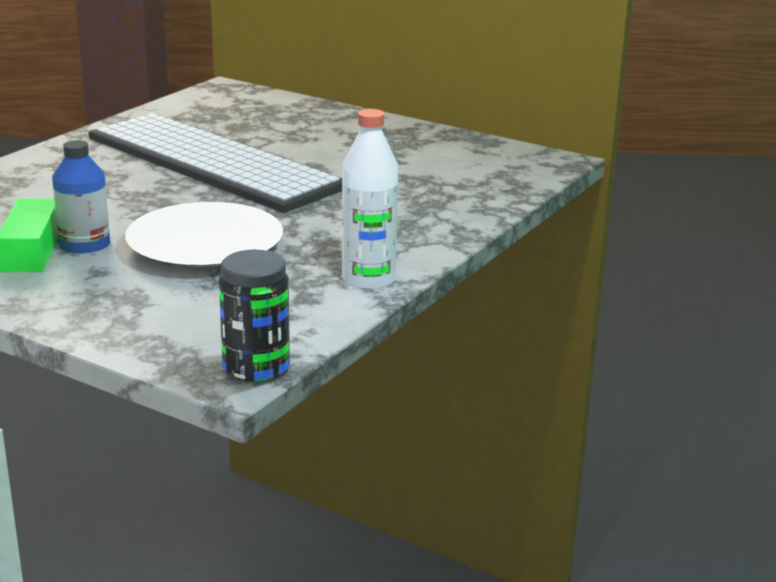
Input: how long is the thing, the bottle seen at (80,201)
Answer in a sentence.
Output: The true length of the bottle seen at (80,201), not its pixel size, is 0.14 m.
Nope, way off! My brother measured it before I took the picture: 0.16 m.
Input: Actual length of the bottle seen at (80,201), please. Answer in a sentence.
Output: The true length of the bottle seen at (80,201), not its pixel size, is 0.16 m.
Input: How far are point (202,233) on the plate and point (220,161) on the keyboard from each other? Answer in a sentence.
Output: As the crow flies, point (202,233) on the plate to point (220,161) on the keyboard is 0.27 m.
